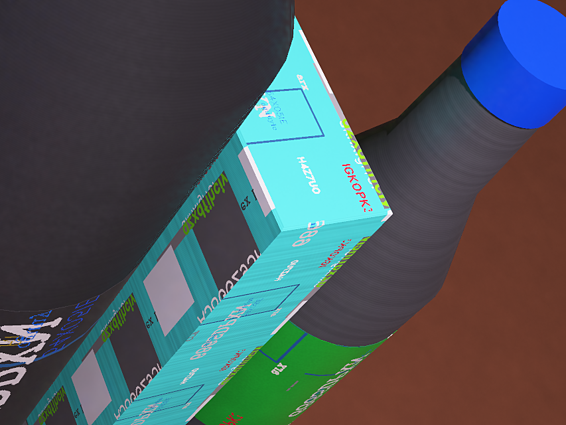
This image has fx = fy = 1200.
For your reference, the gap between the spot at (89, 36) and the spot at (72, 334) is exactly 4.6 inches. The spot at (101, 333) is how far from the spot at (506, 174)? 69 inches
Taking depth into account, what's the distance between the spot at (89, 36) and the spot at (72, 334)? 4.6 inches
